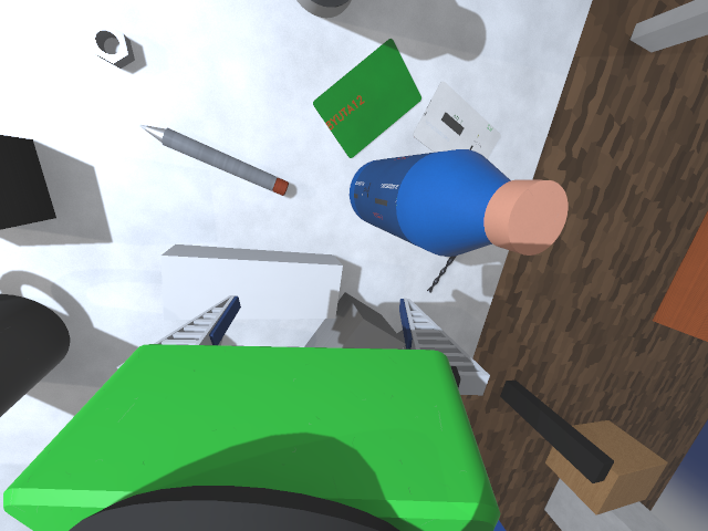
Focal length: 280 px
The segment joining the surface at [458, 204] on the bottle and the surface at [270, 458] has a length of 0.12m.
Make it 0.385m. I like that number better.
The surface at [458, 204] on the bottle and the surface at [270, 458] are 0.12m apart.
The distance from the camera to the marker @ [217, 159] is 0.207m.
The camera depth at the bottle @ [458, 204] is 0.13m.
